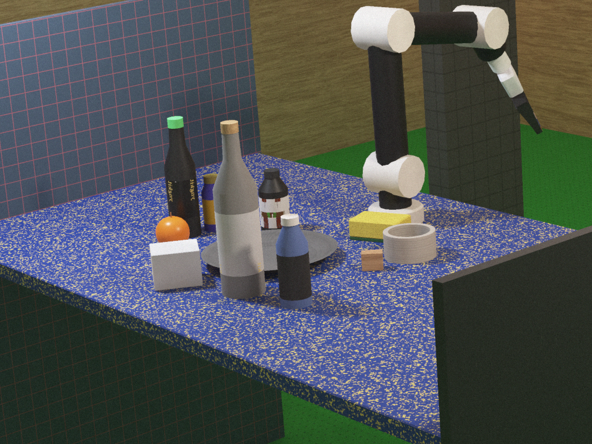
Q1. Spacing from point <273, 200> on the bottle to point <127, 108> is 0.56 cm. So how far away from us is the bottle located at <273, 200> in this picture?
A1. It's roughly 3.32 metres from the lens.

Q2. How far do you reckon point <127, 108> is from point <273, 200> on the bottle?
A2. It looks closer to 0.56 metres, so I'd double-check that 0.56 cm.

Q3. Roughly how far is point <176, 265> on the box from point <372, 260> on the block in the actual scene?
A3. Straight line: 0.34 metres.

